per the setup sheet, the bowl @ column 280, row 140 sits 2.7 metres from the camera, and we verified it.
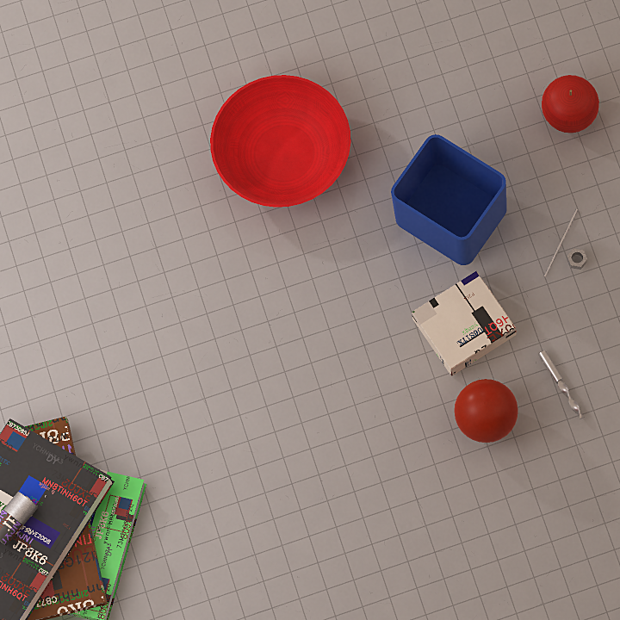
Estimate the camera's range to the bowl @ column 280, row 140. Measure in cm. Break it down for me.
Distance = 270.0 cm (from the question)
So the depth is 270.0 cm.
